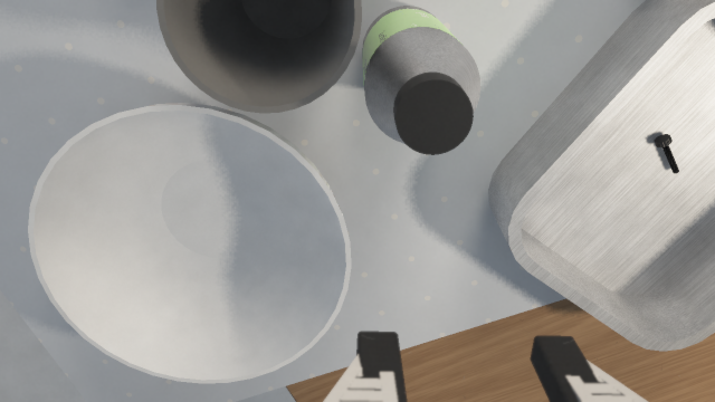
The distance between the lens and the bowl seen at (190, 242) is 398mm.
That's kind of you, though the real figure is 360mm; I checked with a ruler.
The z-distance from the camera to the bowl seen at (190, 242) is 360mm.
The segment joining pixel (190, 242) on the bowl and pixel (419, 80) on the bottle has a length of 214mm.
